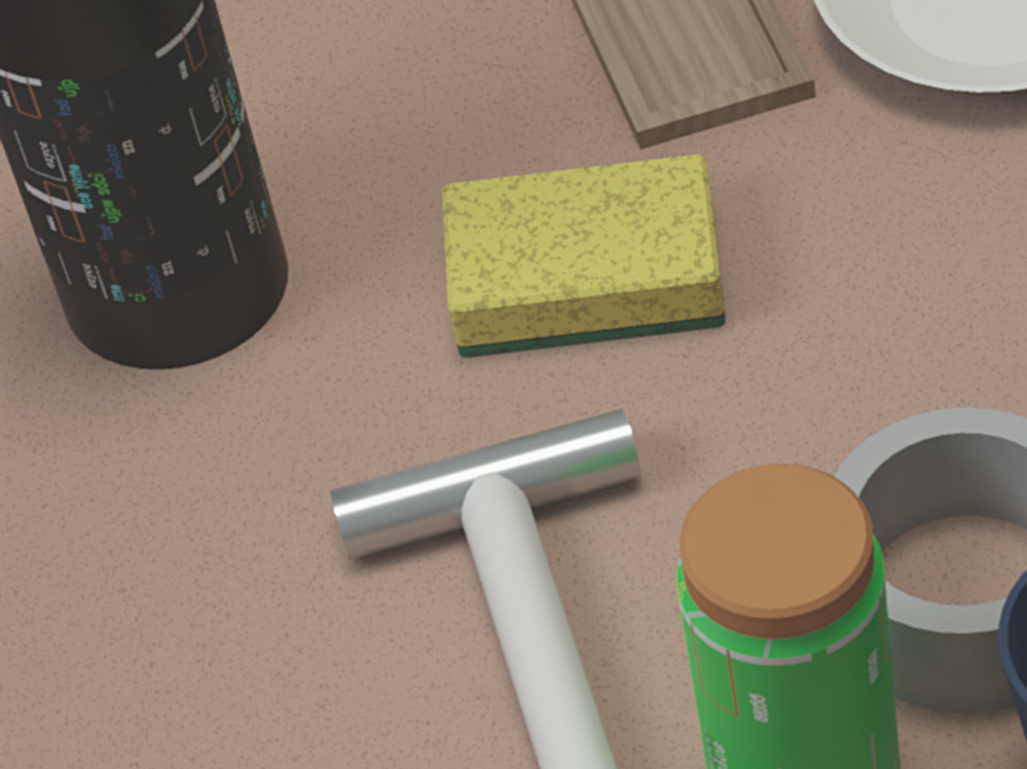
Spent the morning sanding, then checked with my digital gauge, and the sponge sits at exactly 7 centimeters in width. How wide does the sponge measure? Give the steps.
Actual span ≈ 7.0 cm (as stated)
There's nothing to calculate: the width is 7.0 cm.
